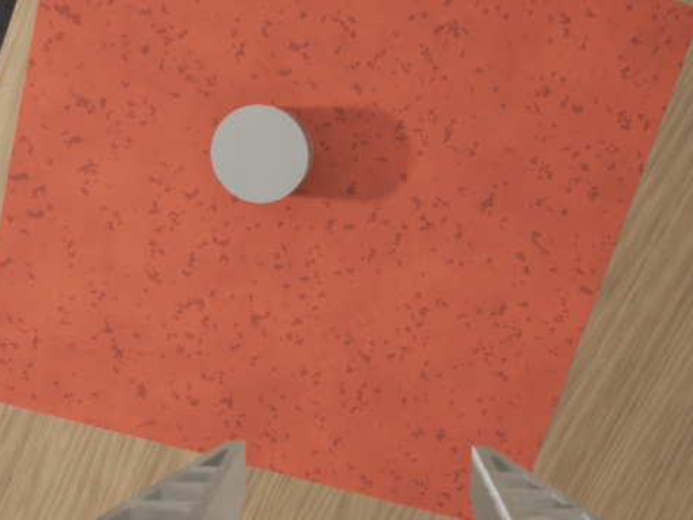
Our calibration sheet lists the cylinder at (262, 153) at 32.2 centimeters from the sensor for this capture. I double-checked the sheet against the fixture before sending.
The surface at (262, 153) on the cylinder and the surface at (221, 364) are 13.7 centimeters apart.
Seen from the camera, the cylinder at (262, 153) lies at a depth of 32.2 centimeters.
